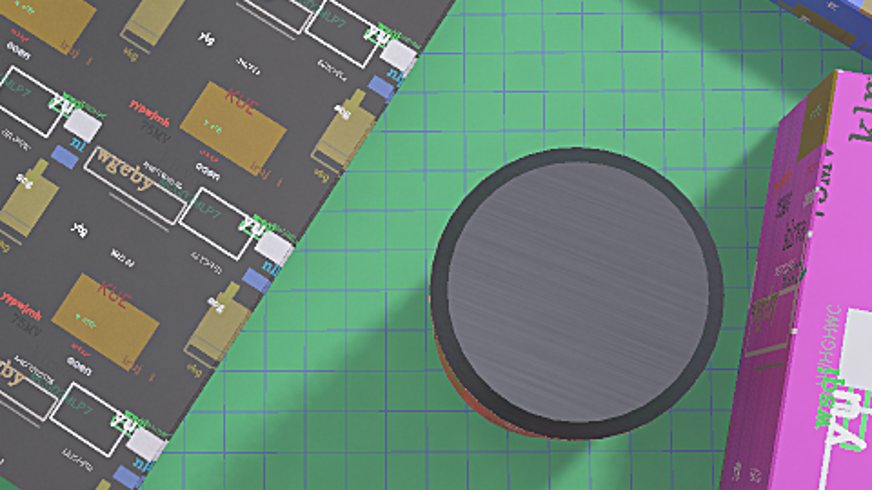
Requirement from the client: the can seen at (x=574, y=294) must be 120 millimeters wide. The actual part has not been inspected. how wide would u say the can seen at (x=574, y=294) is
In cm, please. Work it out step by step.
Depth ≈ 40.7 cm
Endpoints: (429, 294), (723, 294)
Apparent size = 723 - 429 = 294 px
Focal length ≈ 1820 px
Real size = depth · apparent size / focal length = 40.7 · 294 / 1820 = 6.6 cm
